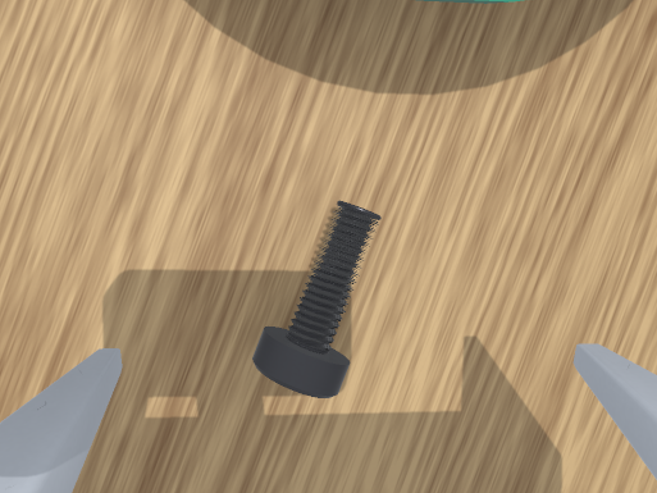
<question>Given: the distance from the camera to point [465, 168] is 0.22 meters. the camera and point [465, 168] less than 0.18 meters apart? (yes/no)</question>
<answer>No</answer>
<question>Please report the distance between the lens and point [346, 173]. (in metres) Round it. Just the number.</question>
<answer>0.21</answer>
